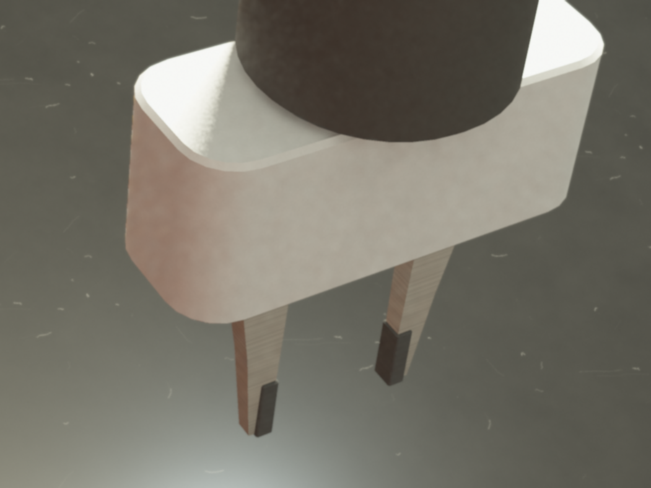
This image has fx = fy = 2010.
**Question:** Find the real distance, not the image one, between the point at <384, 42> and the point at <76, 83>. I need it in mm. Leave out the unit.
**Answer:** 1401

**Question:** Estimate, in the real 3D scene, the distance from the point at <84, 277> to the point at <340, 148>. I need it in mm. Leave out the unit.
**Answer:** 1214

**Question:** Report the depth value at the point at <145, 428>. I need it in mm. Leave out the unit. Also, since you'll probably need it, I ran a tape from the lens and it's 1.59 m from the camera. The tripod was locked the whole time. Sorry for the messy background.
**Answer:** 1590

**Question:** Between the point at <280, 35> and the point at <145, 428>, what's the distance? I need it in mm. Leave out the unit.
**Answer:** 1138

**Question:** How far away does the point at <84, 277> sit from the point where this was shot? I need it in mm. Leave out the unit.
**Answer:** 1682

